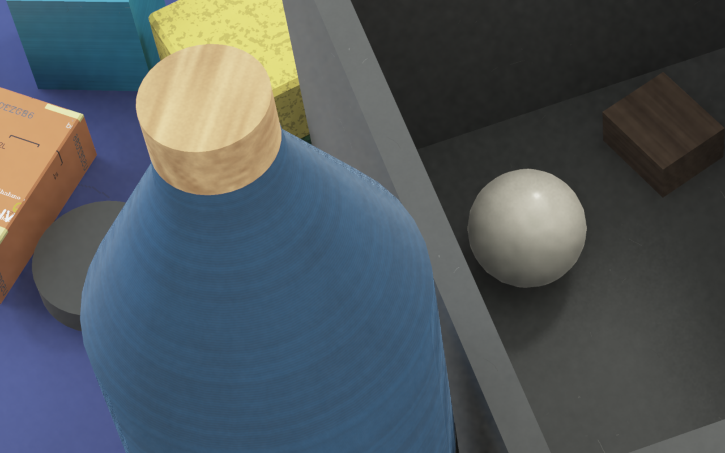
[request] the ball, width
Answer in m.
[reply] 0.042m
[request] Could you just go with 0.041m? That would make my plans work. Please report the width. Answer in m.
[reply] 0.042m
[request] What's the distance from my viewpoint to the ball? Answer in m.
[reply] 0.787m
